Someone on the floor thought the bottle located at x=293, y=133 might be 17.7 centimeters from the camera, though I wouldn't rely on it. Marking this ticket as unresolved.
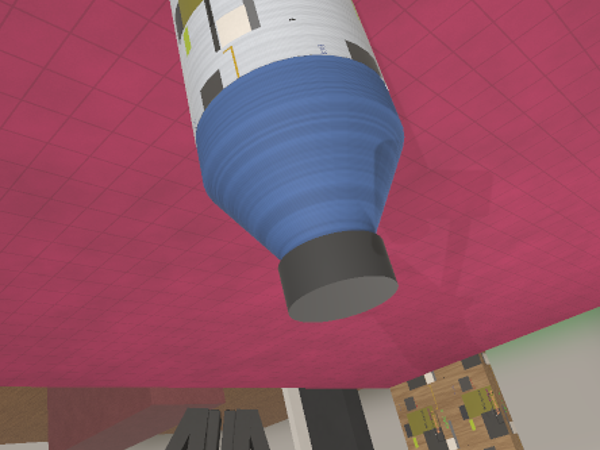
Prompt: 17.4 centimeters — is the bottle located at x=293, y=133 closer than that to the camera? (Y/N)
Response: Y

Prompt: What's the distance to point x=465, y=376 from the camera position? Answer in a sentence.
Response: The depth is 193.6 centimeters.

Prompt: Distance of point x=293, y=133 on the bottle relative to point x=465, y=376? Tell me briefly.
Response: Straight line: 195.4 centimeters.

